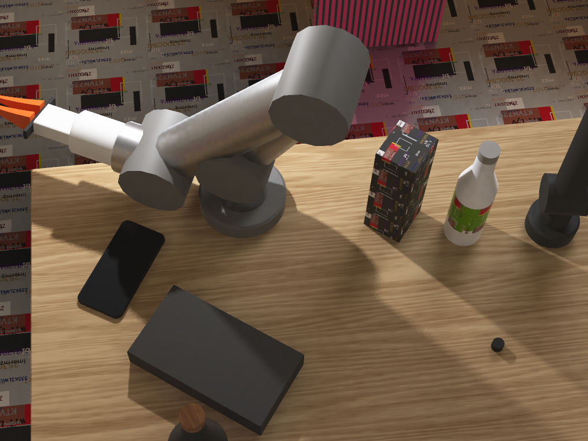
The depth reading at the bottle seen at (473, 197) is 1.49 m.
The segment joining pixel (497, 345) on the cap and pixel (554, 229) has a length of 0.21 m.
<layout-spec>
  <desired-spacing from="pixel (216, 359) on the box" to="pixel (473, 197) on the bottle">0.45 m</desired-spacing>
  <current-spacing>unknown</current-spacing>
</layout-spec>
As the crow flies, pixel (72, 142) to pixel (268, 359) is 0.45 m.
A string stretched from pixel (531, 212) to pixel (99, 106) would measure 1.6 m.
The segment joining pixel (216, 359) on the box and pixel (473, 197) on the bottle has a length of 0.44 m.
